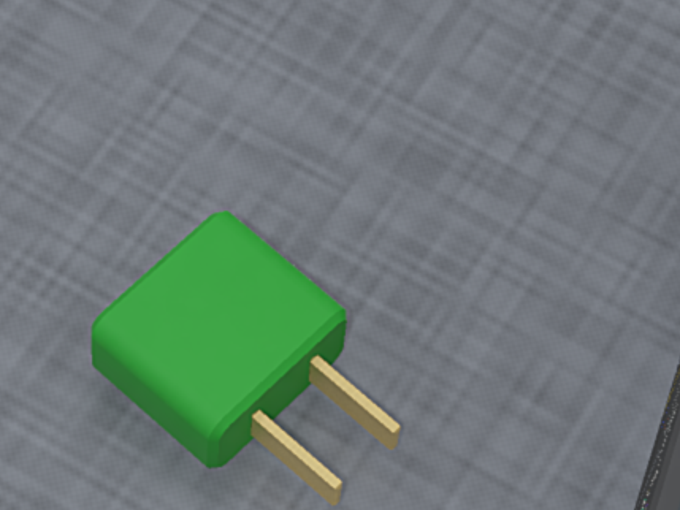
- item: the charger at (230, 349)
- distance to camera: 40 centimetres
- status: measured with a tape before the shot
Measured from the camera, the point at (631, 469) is 41 centimetres away.
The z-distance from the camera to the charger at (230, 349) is 40 centimetres.
